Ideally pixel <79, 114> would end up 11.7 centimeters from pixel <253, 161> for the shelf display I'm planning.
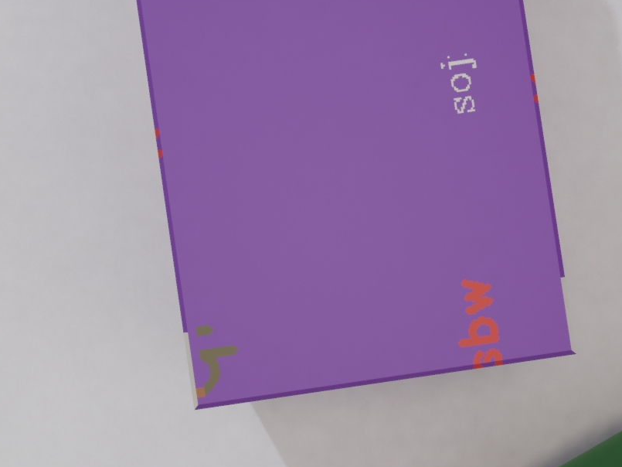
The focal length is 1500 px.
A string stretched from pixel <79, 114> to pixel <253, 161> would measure 9.3 centimeters.
